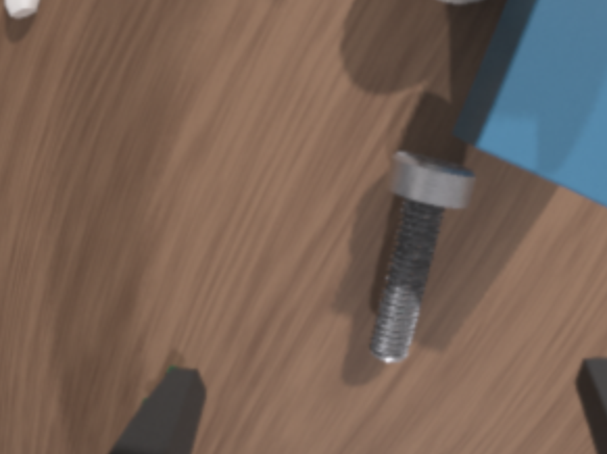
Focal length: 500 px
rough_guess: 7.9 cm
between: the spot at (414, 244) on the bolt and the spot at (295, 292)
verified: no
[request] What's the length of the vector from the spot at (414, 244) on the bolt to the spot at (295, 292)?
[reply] Looks like 6 cm.
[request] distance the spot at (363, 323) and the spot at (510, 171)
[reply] Estimated: 8.6 cm.
